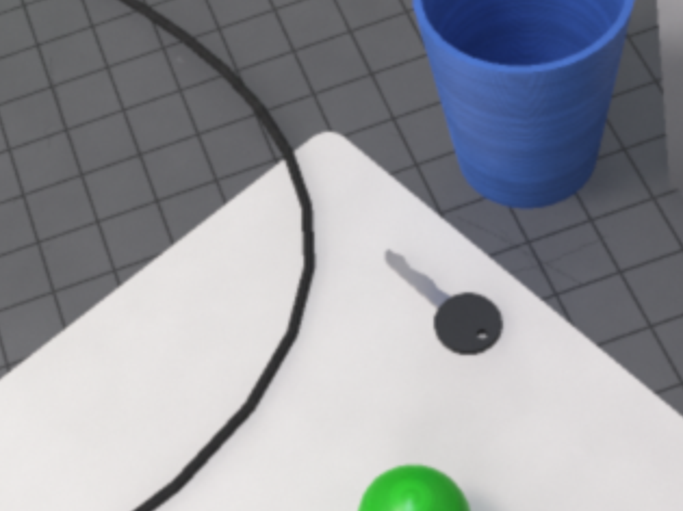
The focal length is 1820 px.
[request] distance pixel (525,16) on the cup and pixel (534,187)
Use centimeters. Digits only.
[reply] 6.8
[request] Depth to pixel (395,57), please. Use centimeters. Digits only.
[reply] 78.6
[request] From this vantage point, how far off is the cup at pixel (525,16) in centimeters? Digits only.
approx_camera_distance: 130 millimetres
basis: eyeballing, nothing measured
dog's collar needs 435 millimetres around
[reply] 72.7
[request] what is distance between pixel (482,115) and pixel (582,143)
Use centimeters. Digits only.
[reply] 4.7
